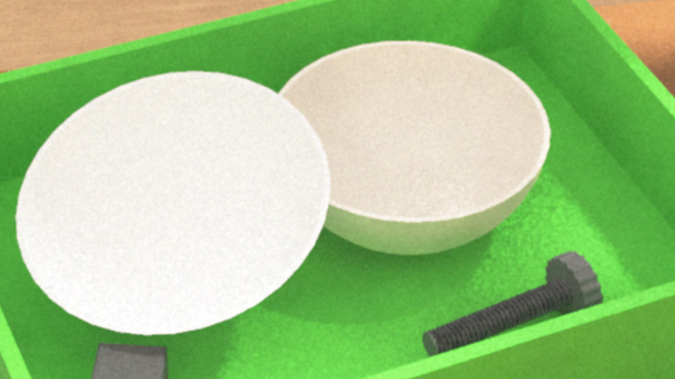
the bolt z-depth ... 1087 mm
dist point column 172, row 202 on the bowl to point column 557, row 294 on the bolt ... 213 mm
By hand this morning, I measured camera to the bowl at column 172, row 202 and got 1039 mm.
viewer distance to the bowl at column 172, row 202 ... 1039 mm
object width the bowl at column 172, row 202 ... 156 mm
